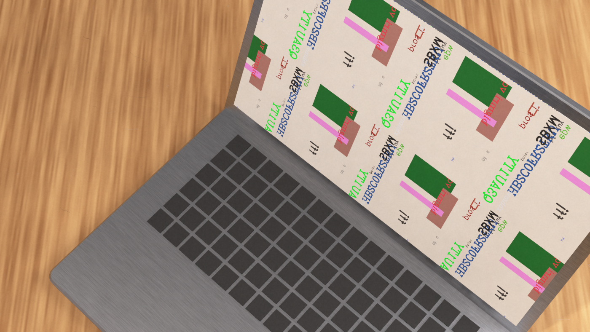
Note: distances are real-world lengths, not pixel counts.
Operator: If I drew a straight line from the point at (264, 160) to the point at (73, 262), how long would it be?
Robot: 181 mm
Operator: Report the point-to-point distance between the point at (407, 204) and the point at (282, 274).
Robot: 115 mm
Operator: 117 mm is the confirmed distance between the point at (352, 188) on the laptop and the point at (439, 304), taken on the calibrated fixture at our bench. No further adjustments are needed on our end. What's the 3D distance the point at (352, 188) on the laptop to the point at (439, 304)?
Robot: 117 mm
